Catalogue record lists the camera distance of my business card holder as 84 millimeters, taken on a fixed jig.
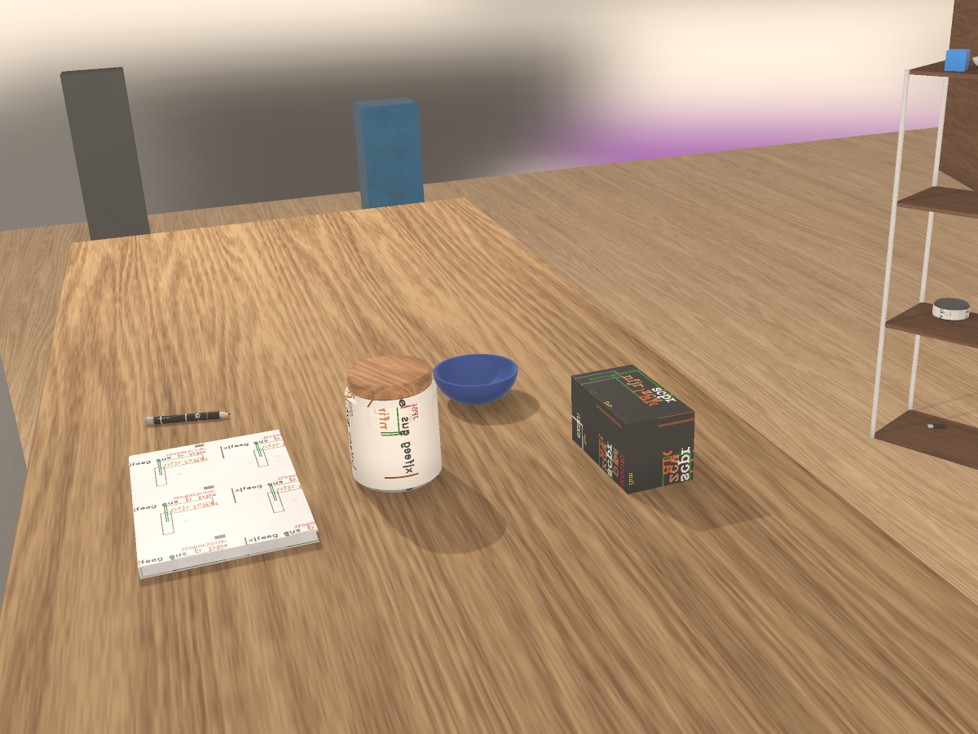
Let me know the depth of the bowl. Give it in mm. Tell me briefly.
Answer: Roughly 1293 millimeters.
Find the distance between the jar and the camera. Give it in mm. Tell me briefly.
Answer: Estimated at 1030 millimeters.
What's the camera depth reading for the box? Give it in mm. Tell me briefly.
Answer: Roughly 1016 millimeters from the viewpoint.
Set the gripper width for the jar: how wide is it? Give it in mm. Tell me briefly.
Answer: Somewhere near 85 millimeters.
